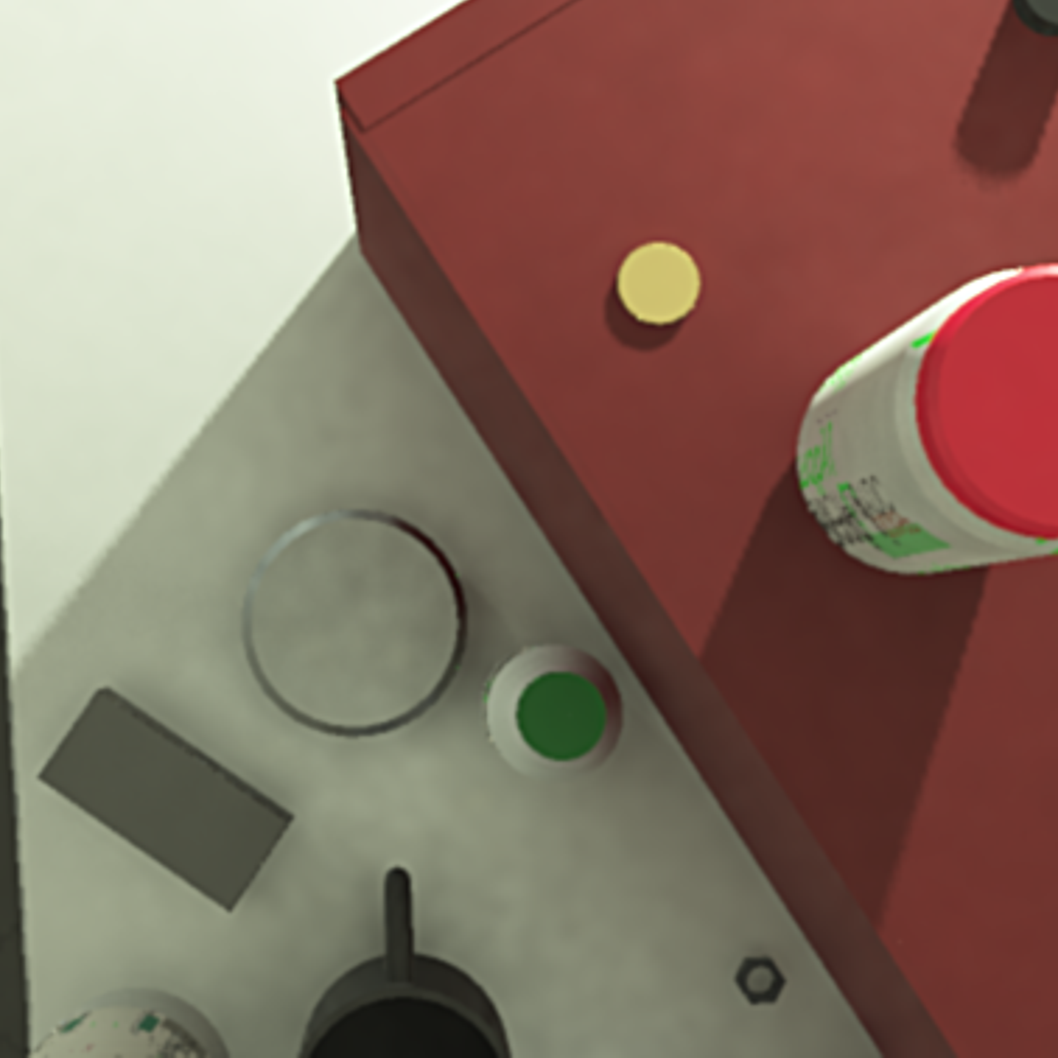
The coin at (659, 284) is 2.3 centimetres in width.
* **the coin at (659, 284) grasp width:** 2.3 centimetres
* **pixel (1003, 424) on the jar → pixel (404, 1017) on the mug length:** 41.5 centimetres
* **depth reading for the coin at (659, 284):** 57.2 centimetres
